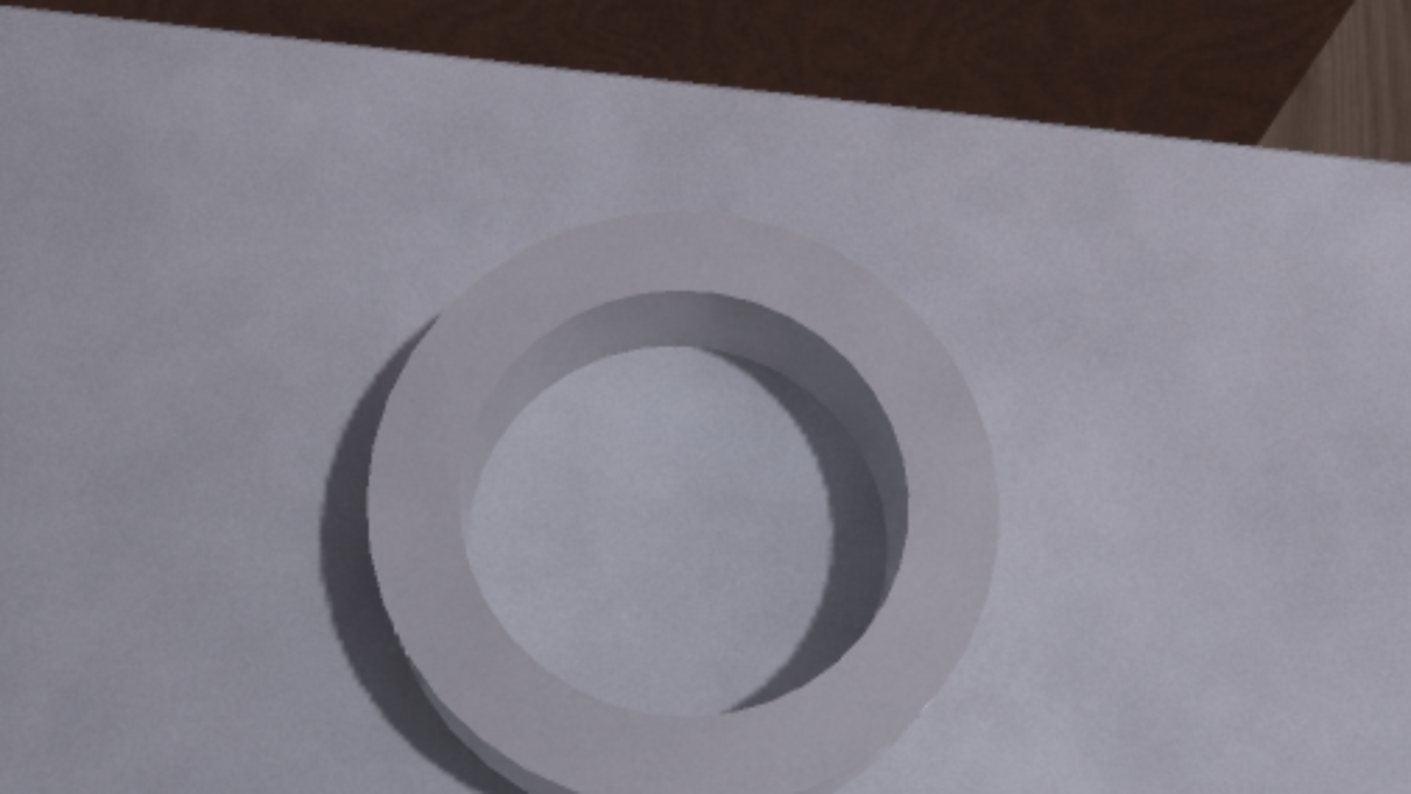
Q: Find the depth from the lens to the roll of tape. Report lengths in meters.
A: The camera depth at the roll of tape is 0.33 m.
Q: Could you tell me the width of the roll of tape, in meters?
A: The width across the roll of tape works out to 0.11 m.
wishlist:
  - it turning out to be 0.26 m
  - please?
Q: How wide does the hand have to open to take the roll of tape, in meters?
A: The roll of tape has a width of 0.11 m.
